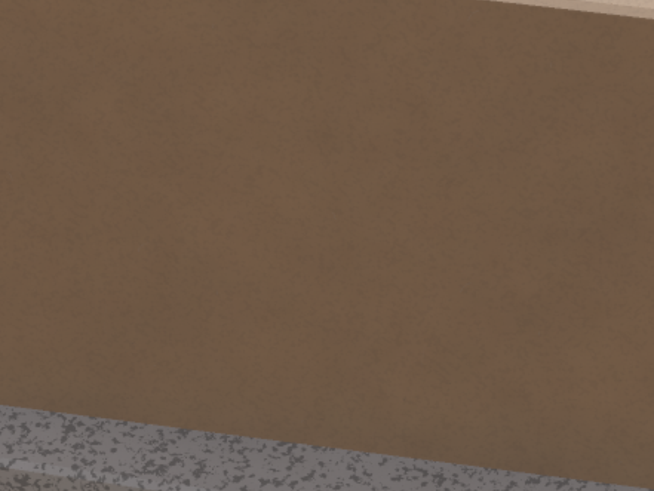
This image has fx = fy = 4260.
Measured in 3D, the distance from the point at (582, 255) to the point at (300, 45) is 103 mm.
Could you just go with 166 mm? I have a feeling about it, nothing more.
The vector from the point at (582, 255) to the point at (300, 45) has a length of 103 mm.
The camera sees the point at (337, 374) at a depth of 1264 mm.
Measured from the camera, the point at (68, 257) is 1257 mm away.
